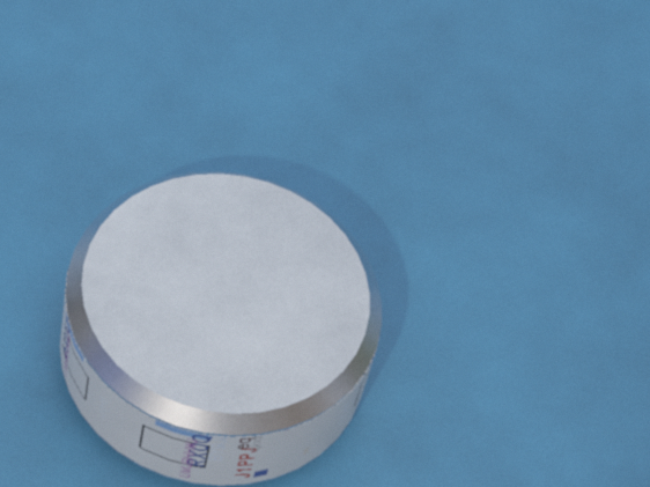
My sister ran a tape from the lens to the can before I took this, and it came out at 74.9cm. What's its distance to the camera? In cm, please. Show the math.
Distance = 74.9 cm (as stated)
Answer: 74.9 cm
